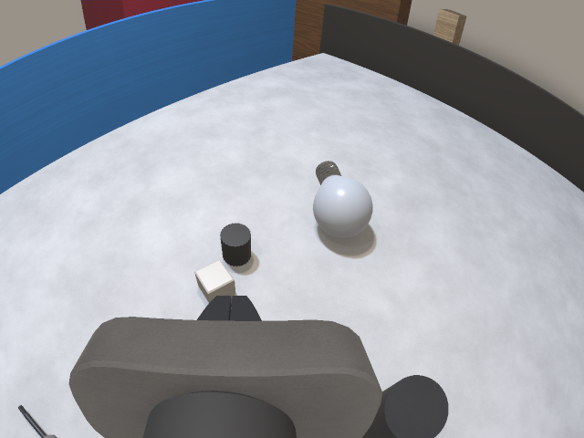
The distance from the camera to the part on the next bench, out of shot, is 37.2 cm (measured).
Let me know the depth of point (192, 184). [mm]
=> about 360 mm
